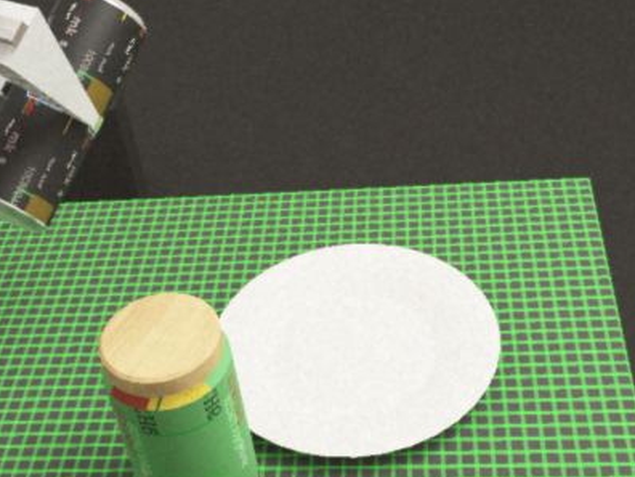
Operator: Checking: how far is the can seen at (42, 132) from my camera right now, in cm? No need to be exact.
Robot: Around 58cm
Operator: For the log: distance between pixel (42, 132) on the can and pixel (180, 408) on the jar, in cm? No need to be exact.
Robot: Around 17cm
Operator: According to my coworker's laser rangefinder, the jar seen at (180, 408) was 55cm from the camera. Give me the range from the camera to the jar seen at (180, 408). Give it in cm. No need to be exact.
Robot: 55cm
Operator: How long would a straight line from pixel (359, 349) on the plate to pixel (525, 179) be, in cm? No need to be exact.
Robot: Around 167cm
